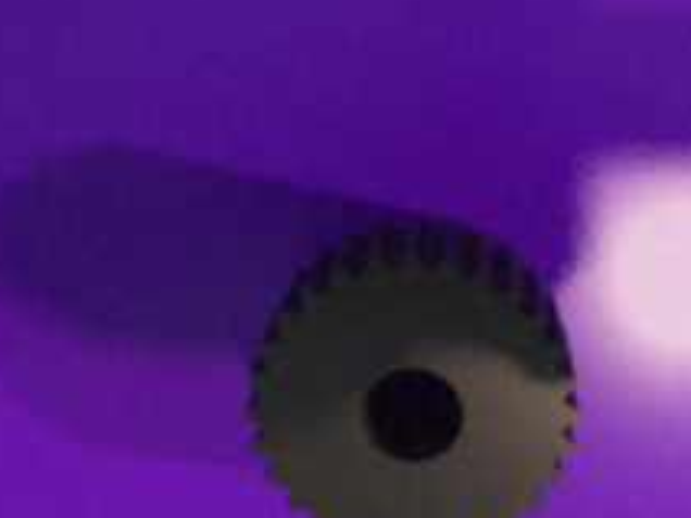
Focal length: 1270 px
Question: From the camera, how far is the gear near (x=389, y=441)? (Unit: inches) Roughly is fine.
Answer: 7

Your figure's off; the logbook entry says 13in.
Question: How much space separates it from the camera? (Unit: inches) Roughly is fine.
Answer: 13

